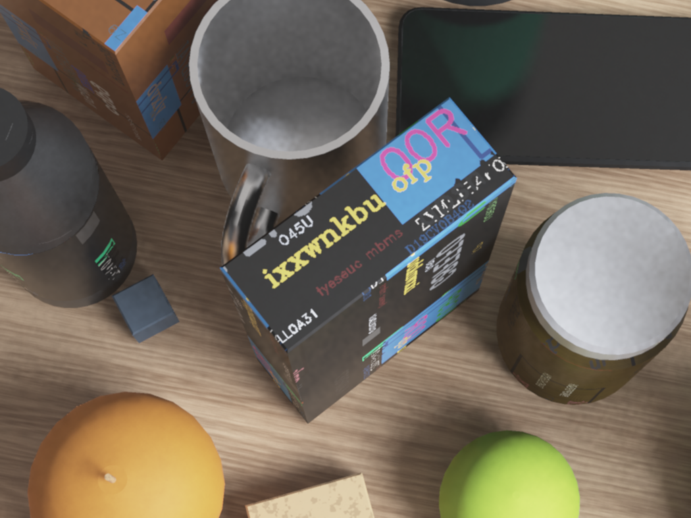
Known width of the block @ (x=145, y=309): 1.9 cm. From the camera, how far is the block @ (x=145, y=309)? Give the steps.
Actual size = 1.9 cm (given)
Endpoints: (124, 320), (166, 297)
Size in pixels = √((166 - 124)² + (320 - 297)²) = 48 px
Focal length ≈ 1470 px
Depth = focal length · actual size / size in pixels = 1470 · 1.9 / 48 = 58.2 cm
